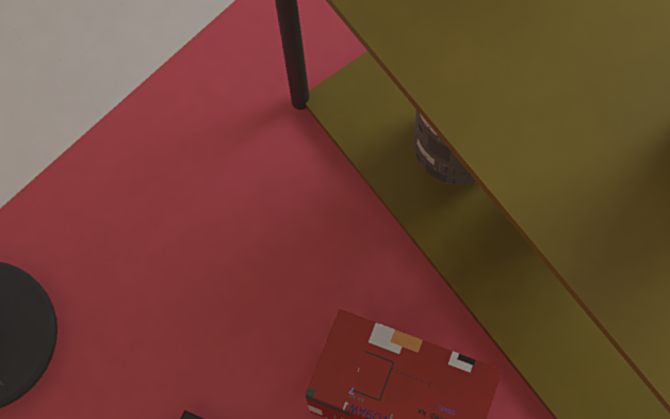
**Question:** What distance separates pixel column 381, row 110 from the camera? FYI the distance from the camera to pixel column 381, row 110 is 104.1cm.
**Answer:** 104.1cm

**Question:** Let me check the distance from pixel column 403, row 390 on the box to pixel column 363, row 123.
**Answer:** roughly 24.3cm

